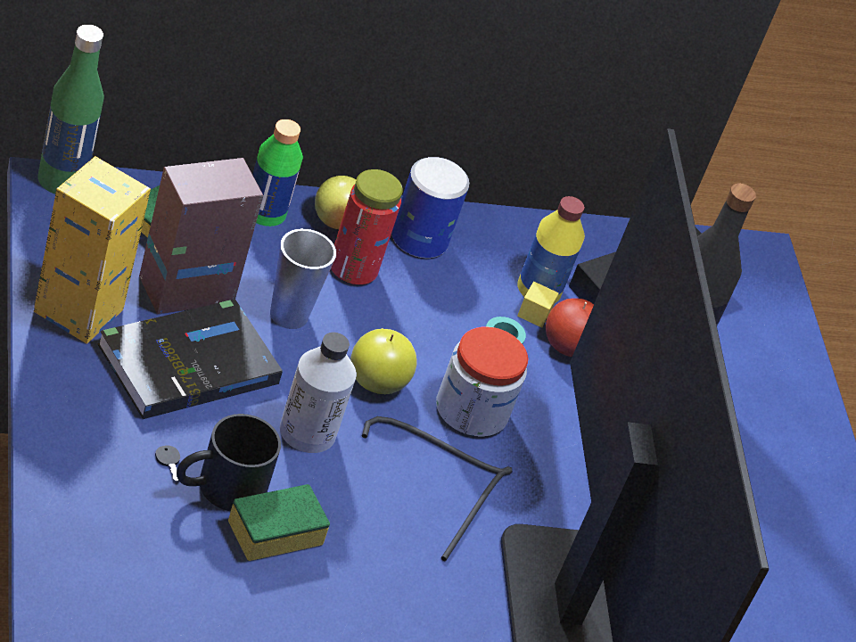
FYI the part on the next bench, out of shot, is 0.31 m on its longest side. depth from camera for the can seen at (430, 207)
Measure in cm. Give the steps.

True size ~ 12.4 cm
Edges: (414, 255), (445, 160)
Size in pixels = sqrt((445 - 414)**2 + (255 - 160)**2) = 100 px
Focal length ~ 2400 px
Distance from the camera = focal length * true size / size in pixels = 2400 * 12.4 / 100 = 297.6 cm
